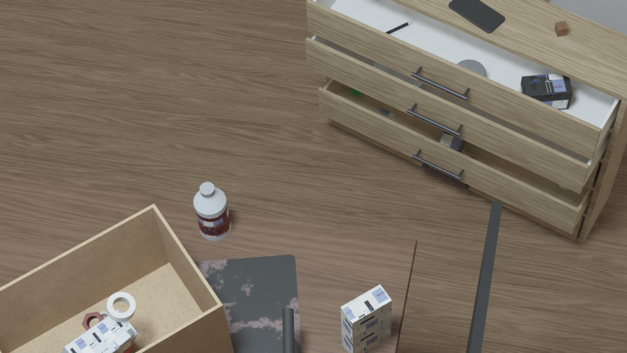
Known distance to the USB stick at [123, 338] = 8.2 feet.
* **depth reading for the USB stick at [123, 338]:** 8.2 feet
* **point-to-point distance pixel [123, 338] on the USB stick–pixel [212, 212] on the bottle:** 1.3 feet
